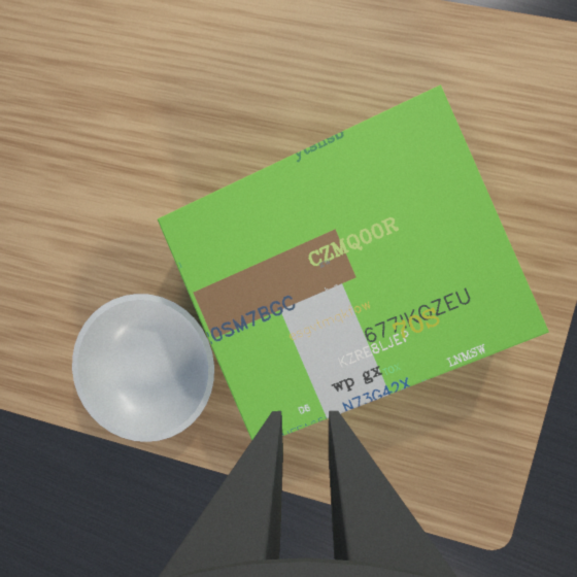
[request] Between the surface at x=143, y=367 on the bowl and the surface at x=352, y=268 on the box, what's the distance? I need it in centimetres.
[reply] 13.2 centimetres
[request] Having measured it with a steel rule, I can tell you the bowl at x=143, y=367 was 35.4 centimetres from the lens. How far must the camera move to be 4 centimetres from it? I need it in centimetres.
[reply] 31.4 centimetres
